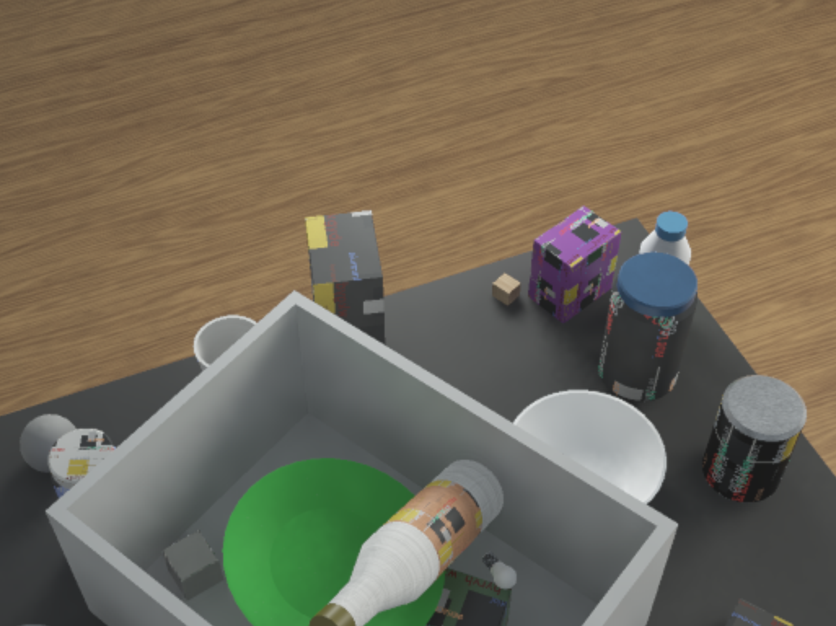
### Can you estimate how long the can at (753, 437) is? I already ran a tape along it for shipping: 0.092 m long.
0.092 m end to end.

